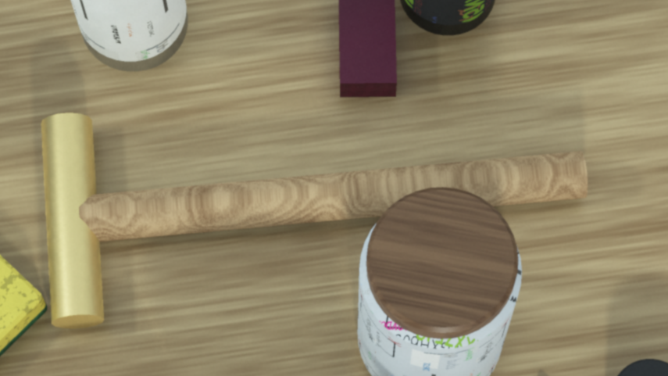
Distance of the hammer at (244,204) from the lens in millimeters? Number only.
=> 1065
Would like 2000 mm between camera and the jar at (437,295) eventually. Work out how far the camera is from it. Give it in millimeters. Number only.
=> 926
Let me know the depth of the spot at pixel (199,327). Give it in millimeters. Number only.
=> 1070
